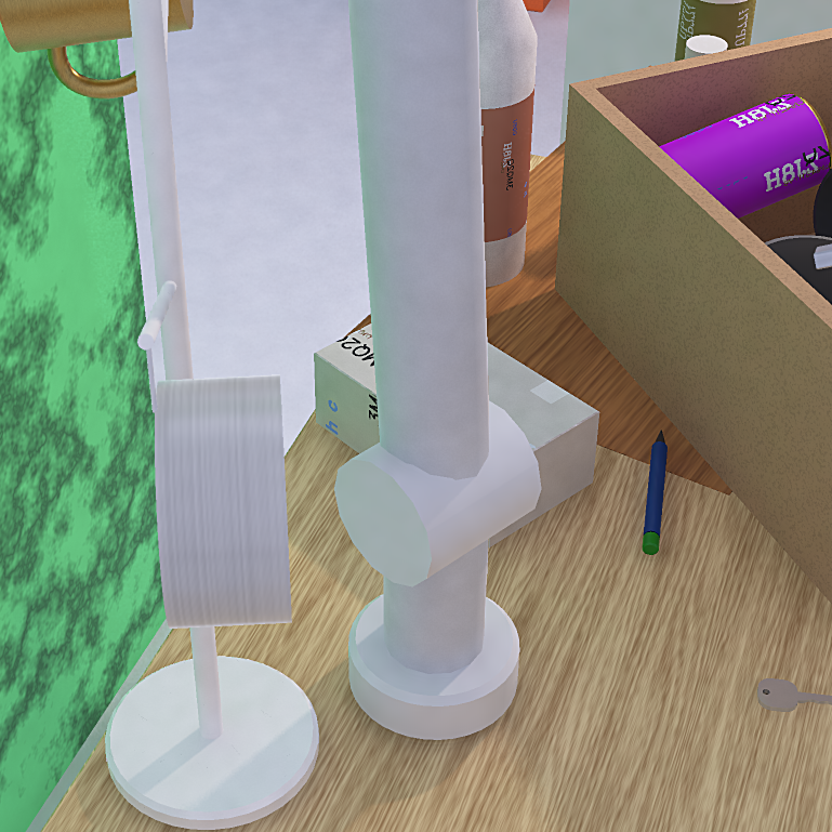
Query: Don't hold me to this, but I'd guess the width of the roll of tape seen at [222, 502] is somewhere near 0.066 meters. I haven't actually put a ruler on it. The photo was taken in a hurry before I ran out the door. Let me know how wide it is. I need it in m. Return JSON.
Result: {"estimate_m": 0.048}
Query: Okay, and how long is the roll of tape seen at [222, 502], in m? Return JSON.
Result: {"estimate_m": 0.095}
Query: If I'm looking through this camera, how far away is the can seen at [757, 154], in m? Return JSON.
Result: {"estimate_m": 1.164}
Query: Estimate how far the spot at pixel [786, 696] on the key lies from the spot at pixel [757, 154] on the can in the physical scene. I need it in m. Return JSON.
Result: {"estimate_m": 0.381}
